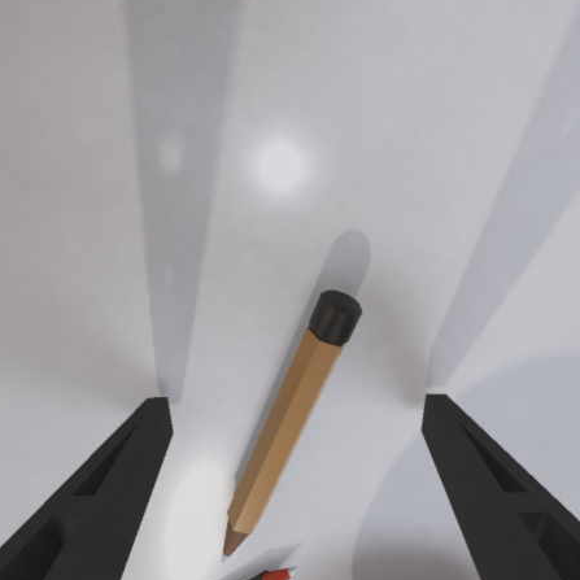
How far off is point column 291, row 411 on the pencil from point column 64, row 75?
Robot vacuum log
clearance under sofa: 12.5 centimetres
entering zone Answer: ~8.2 centimetres
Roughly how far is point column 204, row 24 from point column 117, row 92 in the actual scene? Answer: Roughly 2 centimetres in a straight line.
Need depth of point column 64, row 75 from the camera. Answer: Roughly 6.2 centimetres from the viewpoint.
